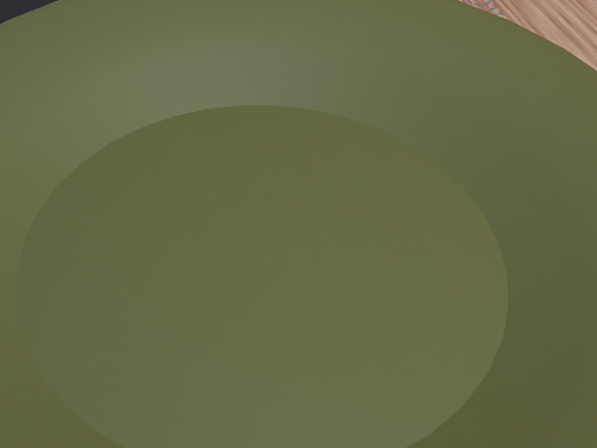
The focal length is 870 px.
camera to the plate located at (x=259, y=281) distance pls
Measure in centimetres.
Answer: 18.9 centimetres.
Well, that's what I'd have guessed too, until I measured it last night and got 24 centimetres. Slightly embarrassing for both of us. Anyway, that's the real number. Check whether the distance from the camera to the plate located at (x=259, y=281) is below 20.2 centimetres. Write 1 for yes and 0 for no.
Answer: 0
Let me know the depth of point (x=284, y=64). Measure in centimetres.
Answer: 30 centimetres.
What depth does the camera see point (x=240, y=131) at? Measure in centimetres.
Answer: 28.4 centimetres.
